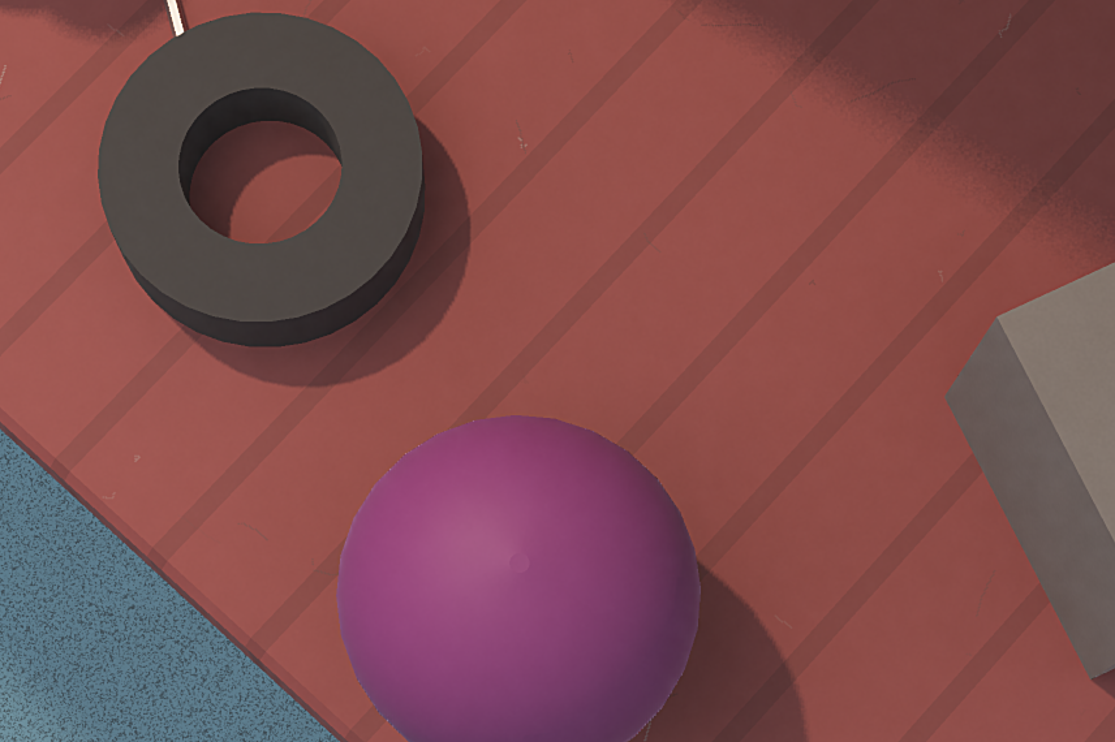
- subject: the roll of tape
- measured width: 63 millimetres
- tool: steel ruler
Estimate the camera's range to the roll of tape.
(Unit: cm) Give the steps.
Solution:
Physical size ≈ 6.3 cm (from the question)
Endpoints: (110, 230), (417, 128)
Size in the image = √((417 − 110)² + (230 − 128)²) = 324 px
Focal length ≈ 2720 px
Depth = focal length × physical size / size in the image = 2720 × 6.3 / 324 = 52.9 cm
